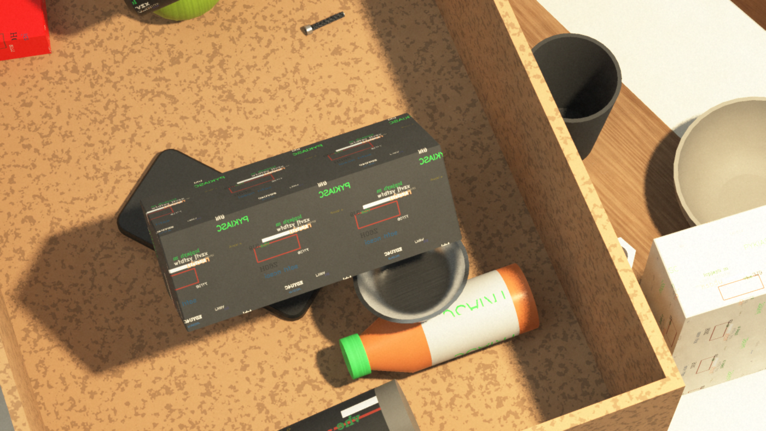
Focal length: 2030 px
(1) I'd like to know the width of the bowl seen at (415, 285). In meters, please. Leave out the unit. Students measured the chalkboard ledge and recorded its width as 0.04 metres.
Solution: 0.08
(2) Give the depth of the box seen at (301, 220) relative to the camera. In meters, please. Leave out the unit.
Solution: 1.34
